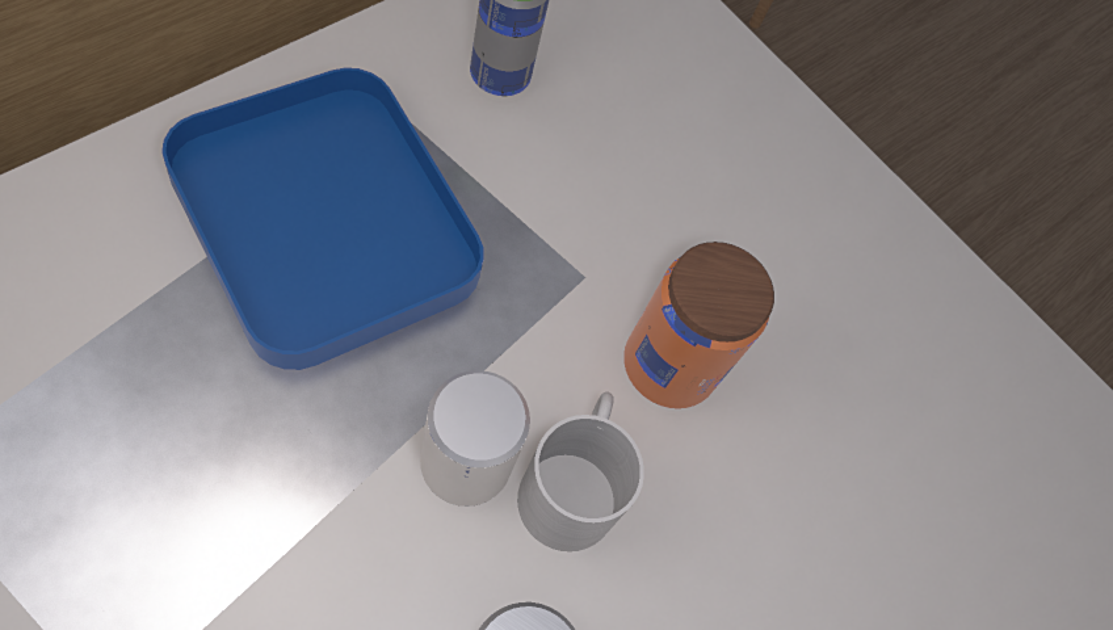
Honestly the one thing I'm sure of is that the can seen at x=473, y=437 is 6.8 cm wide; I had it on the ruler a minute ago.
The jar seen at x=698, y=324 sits 72.7 cm from the camera.
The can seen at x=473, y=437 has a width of 6.8 cm.
